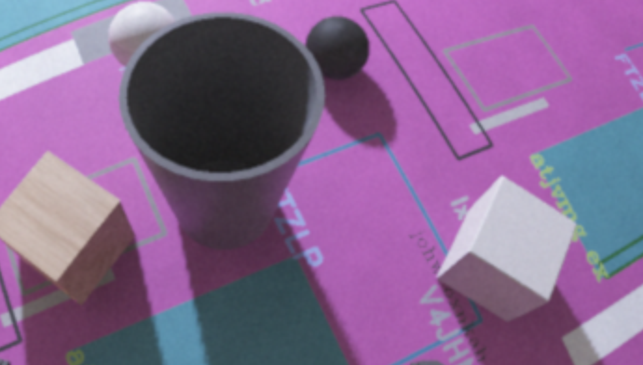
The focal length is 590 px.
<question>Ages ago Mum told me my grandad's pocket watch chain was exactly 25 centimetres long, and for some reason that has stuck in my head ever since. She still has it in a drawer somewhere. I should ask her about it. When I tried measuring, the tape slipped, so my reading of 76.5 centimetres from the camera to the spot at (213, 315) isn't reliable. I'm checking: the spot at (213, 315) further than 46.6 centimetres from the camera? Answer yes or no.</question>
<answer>no</answer>
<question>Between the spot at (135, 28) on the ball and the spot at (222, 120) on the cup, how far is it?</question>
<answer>8.1 centimetres</answer>
